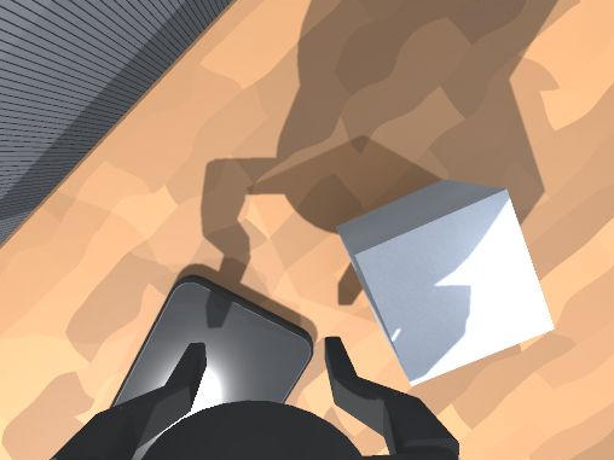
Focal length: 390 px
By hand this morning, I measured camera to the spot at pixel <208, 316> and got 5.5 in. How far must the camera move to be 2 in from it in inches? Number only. 3.5
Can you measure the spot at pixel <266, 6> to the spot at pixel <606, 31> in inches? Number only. 4.4
